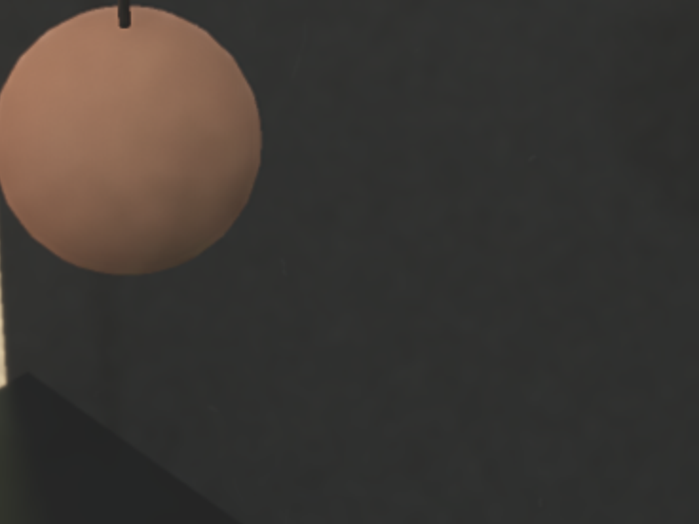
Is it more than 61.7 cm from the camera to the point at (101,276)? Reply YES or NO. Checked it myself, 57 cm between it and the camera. NO
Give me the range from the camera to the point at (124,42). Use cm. 31
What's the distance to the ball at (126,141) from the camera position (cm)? 30.5
